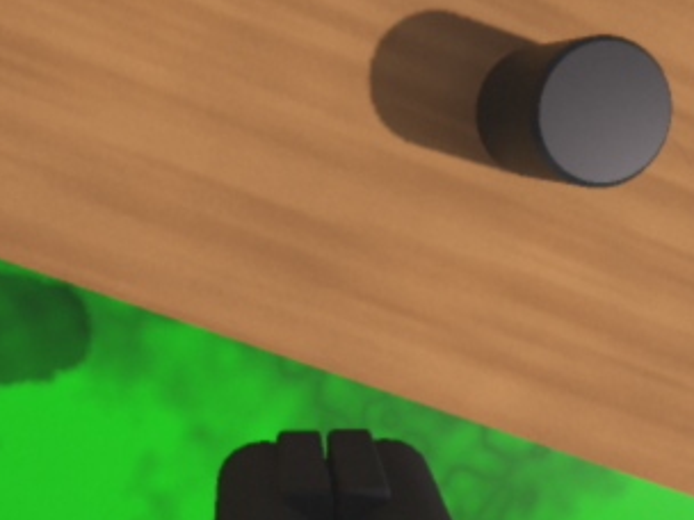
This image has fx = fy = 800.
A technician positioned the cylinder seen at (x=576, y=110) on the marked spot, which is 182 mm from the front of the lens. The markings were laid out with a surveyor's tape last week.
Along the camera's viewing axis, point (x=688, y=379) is 240 mm out.
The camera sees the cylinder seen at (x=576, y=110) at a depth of 182 mm.
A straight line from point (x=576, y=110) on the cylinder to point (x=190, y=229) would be 94 mm long.
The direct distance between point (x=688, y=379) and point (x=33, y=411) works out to 178 mm.
